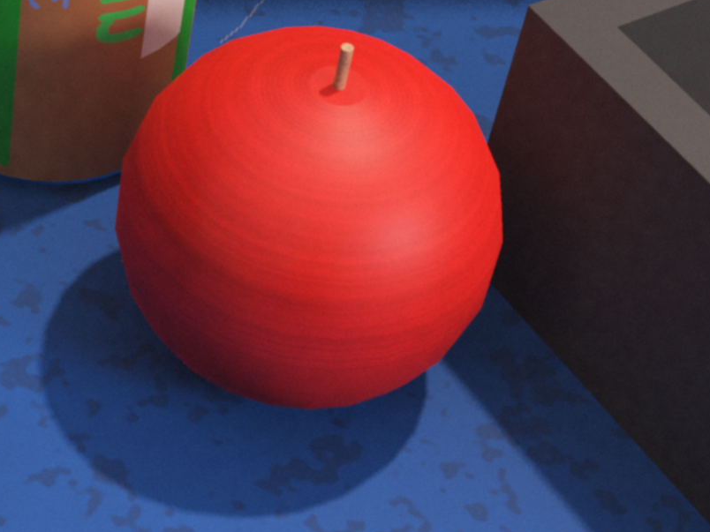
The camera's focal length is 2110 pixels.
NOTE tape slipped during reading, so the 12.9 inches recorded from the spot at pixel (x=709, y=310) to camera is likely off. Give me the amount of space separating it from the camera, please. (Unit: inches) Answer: It's about 17.1 inches away.
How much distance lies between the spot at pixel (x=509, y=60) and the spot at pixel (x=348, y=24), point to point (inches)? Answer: Roughly 1.7 inches.
